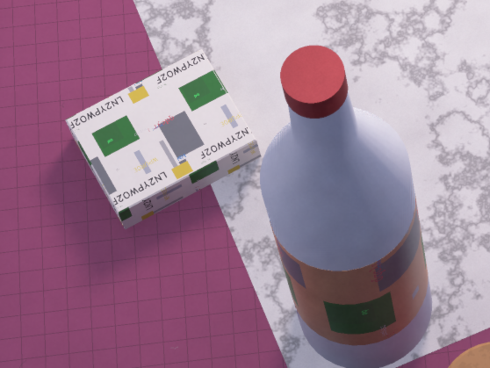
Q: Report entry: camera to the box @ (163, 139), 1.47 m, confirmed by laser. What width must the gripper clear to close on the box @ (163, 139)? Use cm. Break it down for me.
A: Distance from the camera = 147.0 cm, as given
Opposite edges: (95, 174), (233, 101)
Apparent size = √((233 - 95)² + (174 - 101)²) = 156 px
Focal length ≈ 2560 px
Actual size = distance from the camera · apparent size / focal length = 147.0 · 156 / 2560 = 9.0 cm
